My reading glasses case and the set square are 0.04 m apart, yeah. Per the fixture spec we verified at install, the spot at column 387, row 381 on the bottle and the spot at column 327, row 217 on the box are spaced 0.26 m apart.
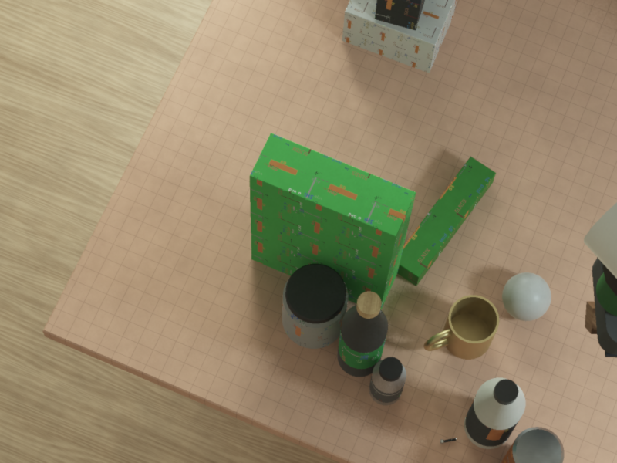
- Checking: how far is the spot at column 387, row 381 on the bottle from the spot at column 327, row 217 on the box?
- 0.26 m
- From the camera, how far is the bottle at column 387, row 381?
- 2.11 m
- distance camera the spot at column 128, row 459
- 2.87 m
